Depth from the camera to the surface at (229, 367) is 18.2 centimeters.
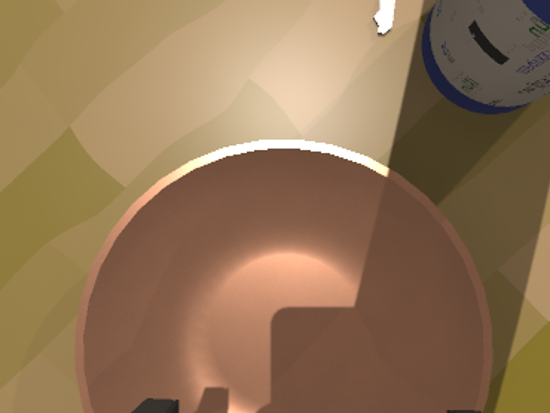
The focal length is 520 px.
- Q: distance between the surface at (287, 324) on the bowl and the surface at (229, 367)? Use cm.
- 2.5 centimeters
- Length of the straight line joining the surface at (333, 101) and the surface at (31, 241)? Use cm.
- 11.9 centimeters
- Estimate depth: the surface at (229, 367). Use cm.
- 18.2 centimeters
